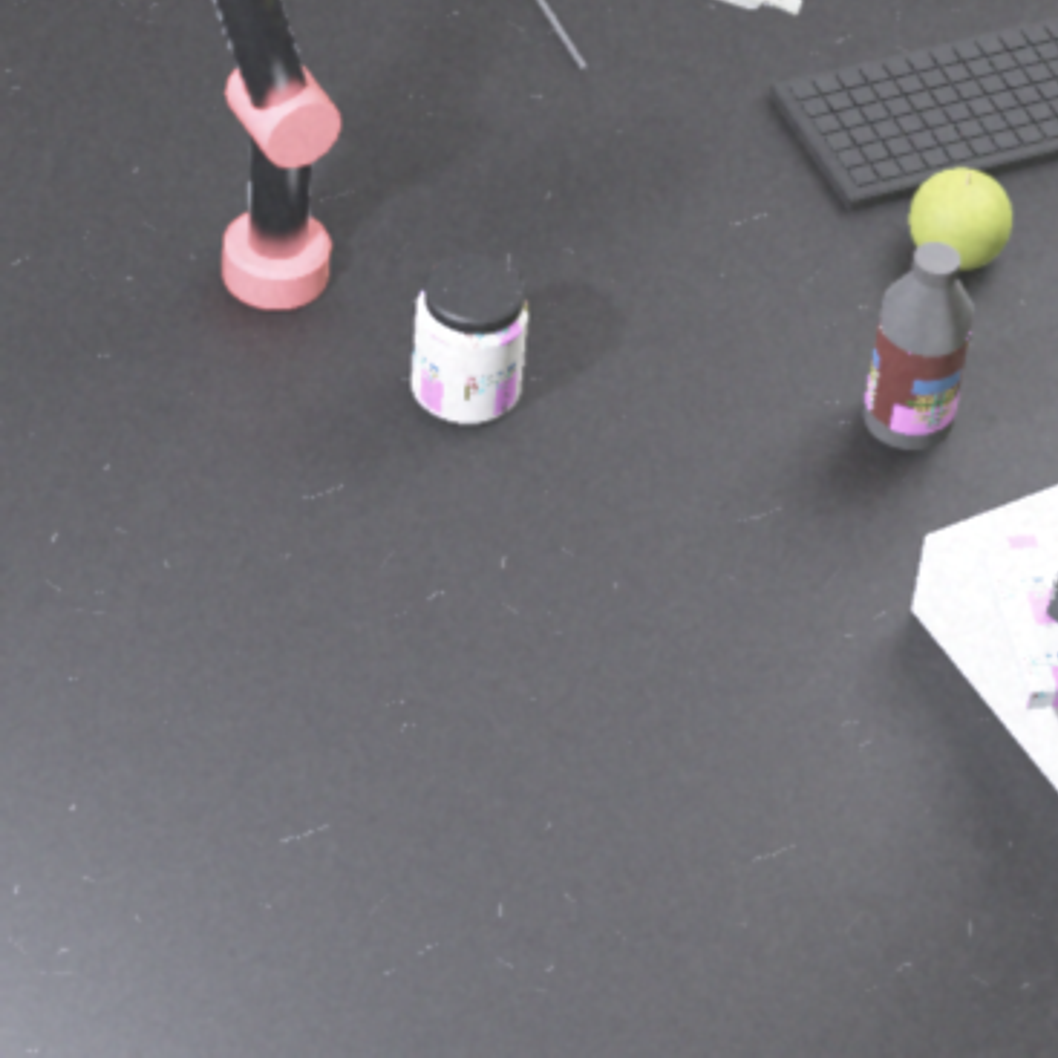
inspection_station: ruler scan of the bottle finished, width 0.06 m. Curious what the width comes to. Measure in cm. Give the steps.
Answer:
Actual size: about 6.0 cm (given)
So the width is 6.0 cm.
